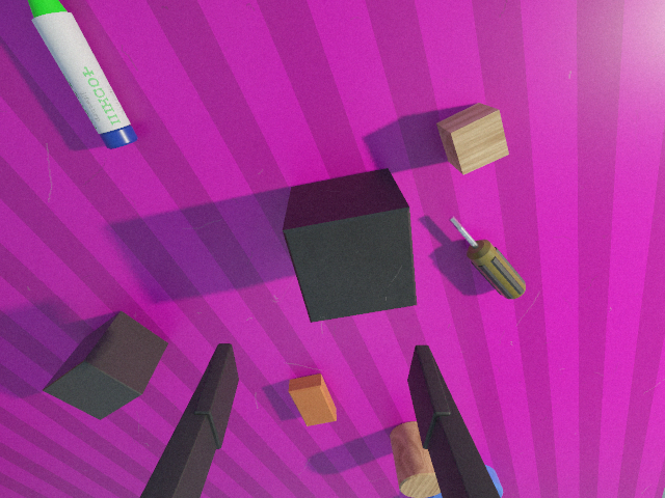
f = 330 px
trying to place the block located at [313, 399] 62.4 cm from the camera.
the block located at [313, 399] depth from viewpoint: 29.6 cm
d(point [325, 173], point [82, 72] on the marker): 12.9 cm
